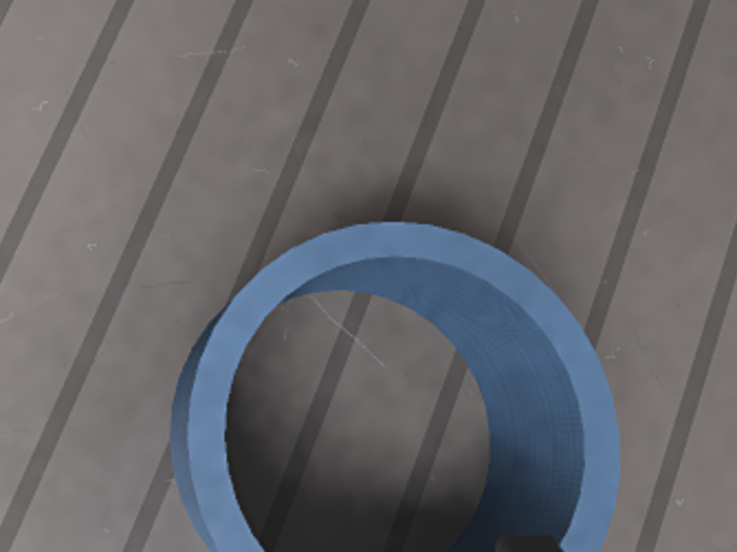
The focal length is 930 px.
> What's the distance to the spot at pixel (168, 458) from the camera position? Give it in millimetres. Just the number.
232
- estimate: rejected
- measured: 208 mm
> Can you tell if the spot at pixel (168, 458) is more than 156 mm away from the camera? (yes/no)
yes
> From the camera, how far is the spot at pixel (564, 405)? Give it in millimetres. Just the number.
196
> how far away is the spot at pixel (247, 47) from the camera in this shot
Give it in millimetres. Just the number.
230
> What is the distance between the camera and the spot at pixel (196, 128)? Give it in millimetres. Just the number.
223
